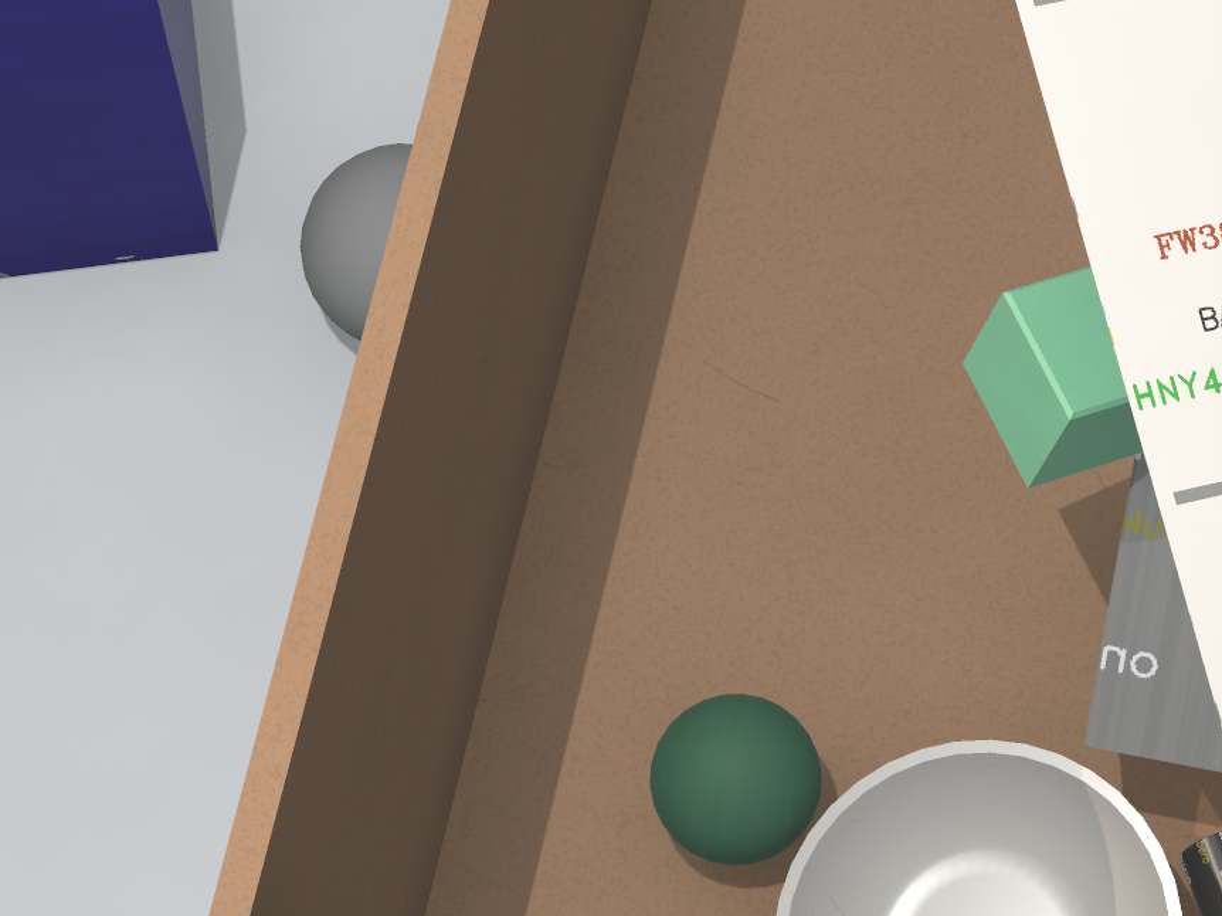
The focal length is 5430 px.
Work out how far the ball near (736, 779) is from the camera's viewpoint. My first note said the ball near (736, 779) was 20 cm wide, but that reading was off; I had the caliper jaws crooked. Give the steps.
Real span ≈ 3.9 cm
Edge pixels: (659, 818), (811, 741)
Span in pixels = sqrt((811 - 659)^2 + (818 - 741)^2) = 170 px
Depth = focal length * real span / span in pixels = 5430 * 3.9 / 170 = 124.6 cm
